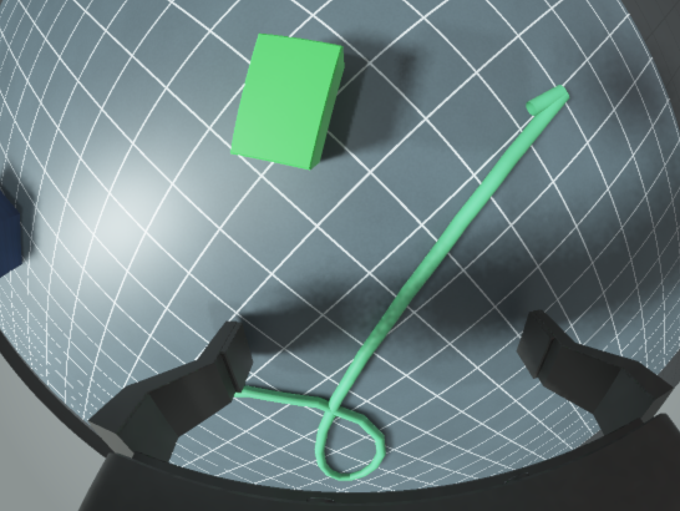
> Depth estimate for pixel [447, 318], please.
3.7 in
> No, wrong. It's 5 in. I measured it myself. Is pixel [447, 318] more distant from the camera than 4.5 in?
yes
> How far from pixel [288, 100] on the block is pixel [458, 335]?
4.9 in
